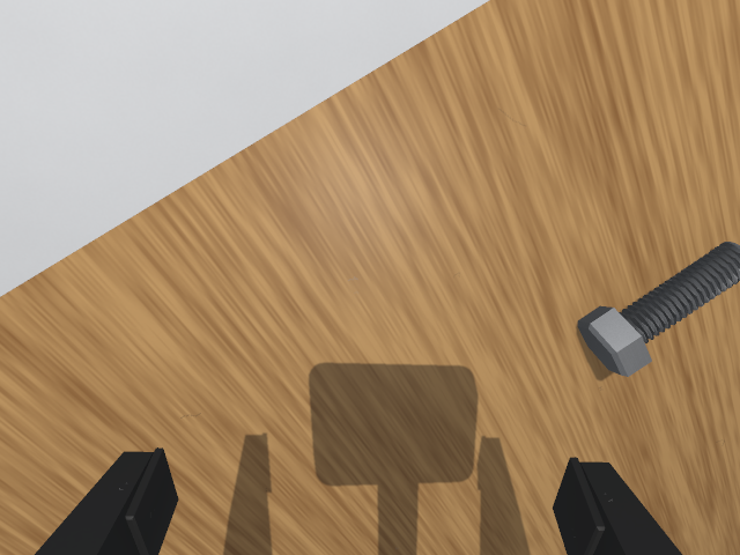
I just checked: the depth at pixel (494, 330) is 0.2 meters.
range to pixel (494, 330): 0.2 meters.
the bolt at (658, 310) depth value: 0.193 meters.
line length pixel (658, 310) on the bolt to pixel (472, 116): 0.104 meters.
